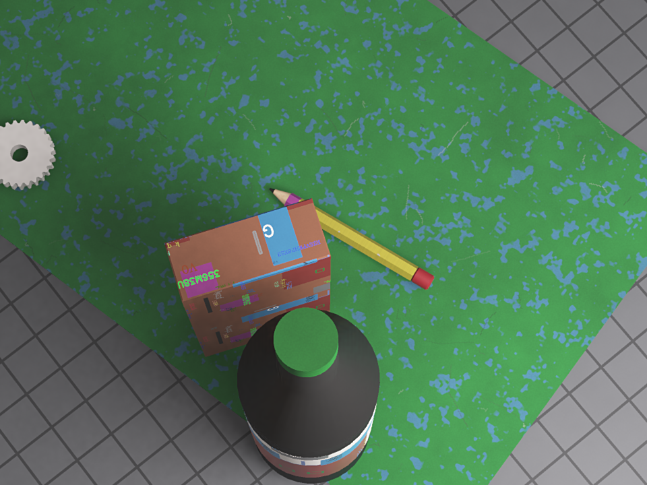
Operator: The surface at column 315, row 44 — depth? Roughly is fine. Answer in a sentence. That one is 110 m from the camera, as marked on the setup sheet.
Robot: Roughly 109 cm. The 110 m figure must have the wrong number or unit.
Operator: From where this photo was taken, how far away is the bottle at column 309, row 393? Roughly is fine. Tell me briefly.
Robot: Estimated at 80 cm.
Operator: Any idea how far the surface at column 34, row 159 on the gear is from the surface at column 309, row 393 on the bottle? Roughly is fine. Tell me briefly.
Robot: Straight line: 35 cm.
